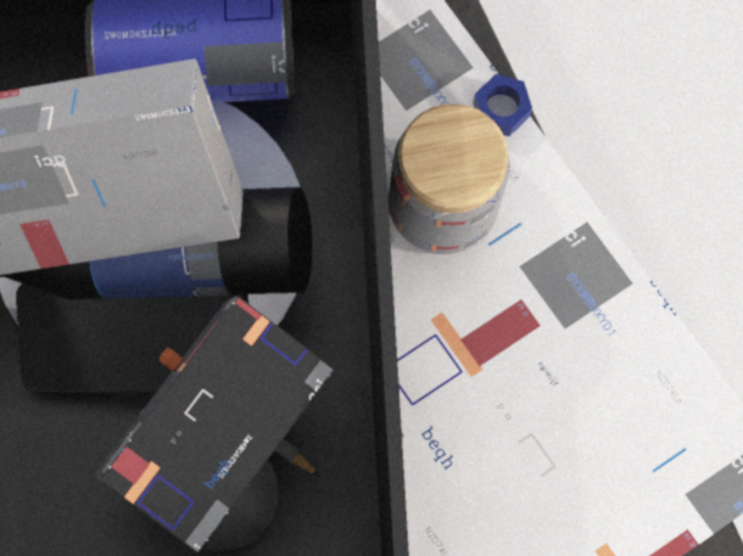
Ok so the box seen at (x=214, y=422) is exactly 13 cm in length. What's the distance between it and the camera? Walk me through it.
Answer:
Real size: about 13.0 cm (from the question)
Endpoints: (146, 513), (283, 330)
Apparent size = sqrt((283 - 146)^2 + (513 - 330)^2) = 229 px
Focal length: about 1980 px
Depth = focal length * real size / apparent size = 1980 * 13.0 / 229 = 112.4 cm
